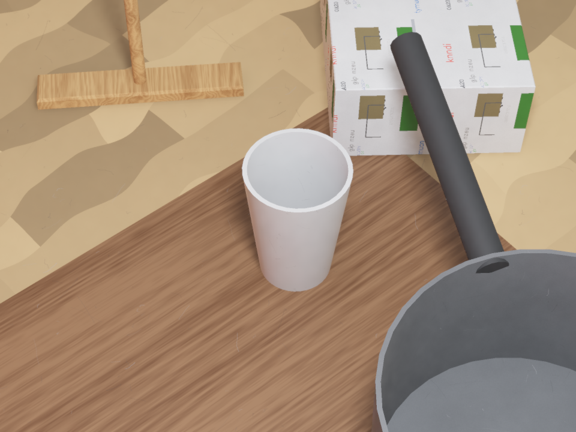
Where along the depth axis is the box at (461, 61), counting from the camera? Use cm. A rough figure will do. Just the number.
90

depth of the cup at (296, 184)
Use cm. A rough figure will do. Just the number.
85

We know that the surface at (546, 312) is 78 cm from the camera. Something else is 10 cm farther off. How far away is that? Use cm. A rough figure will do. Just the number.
88

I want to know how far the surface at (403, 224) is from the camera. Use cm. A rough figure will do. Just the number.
90

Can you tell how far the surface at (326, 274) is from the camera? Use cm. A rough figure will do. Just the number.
86

